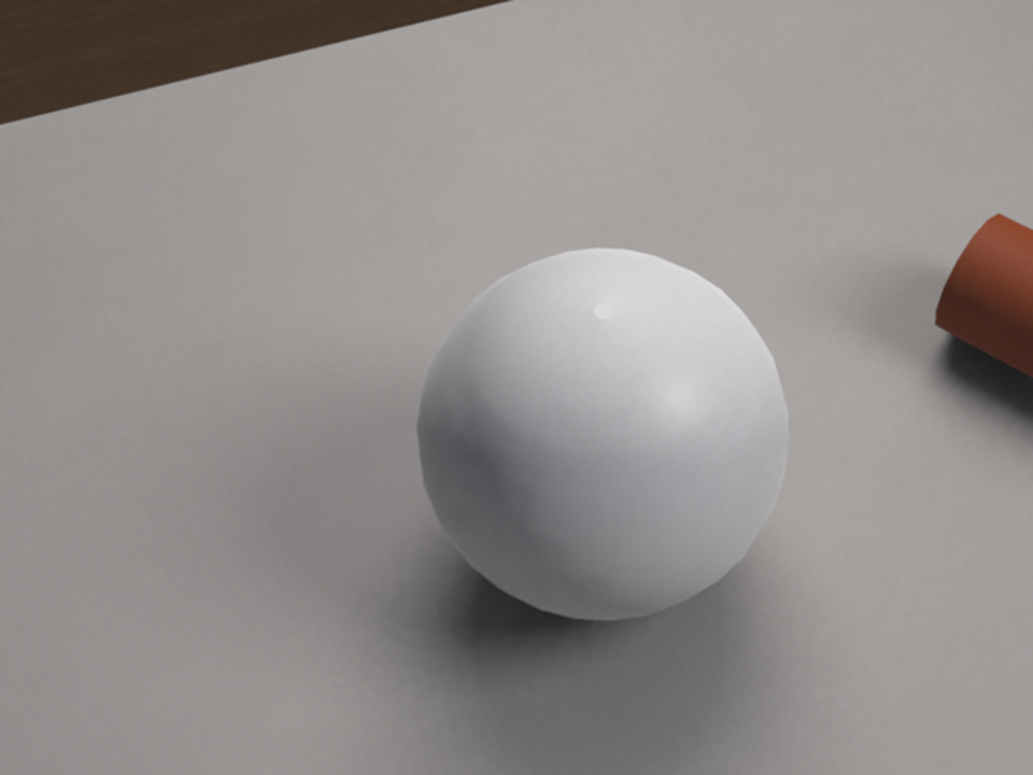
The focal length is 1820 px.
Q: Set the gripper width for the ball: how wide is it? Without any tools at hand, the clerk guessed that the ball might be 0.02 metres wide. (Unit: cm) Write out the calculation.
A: Depth ≈ 29.5 cm
Edges: (445, 336), (758, 531)
Size in pixels = √((758 − 445)² + (531 − 336)²) = 369 px
Actual size = depth × size in pixels ÷ focal length = 29.5 × 369 ÷ 1820 = 6.0 cm
